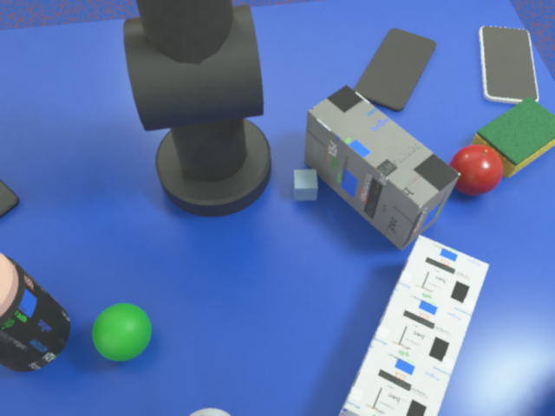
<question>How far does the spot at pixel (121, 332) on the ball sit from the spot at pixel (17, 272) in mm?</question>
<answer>The 3D distance between the spot at pixel (121, 332) on the ball and the spot at pixel (17, 272) comes to 108 millimetres.</answer>
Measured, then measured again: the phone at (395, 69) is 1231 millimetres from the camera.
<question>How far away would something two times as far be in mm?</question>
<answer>Going by the figure you gave, it's 2462 millimetres.</answer>
